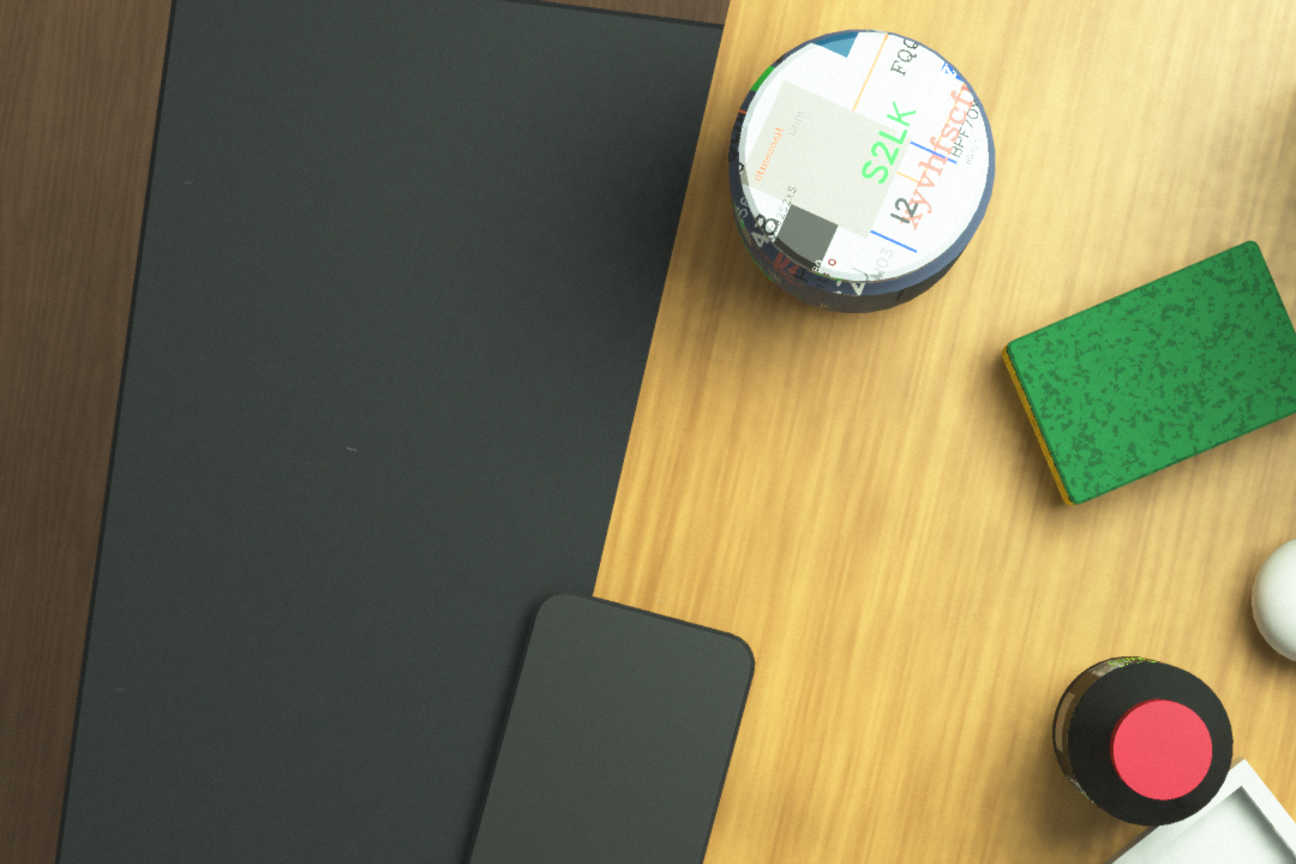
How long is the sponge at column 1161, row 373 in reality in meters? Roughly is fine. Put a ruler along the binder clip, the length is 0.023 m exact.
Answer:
0.09 m
